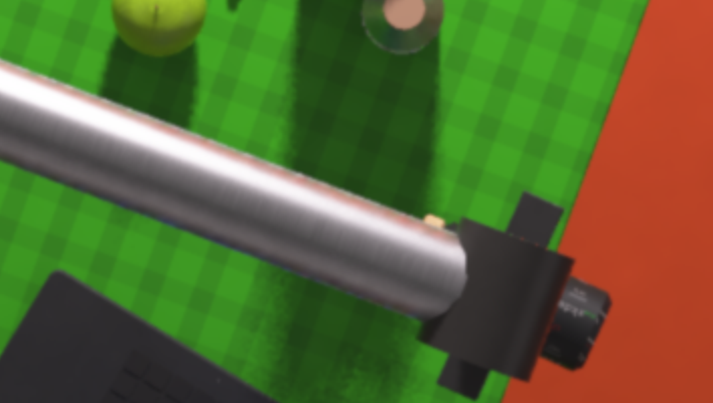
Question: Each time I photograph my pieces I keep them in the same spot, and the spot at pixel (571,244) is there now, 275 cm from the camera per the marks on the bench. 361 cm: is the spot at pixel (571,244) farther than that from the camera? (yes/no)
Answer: No

